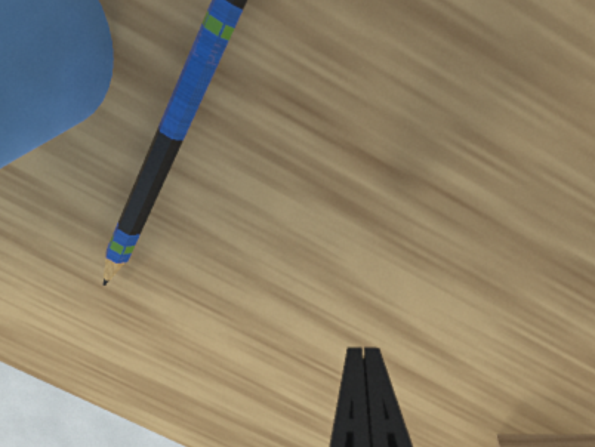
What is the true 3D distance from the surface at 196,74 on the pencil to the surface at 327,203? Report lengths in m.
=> 0.06
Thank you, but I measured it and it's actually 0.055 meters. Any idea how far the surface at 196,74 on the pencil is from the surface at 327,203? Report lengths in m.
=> 0.055
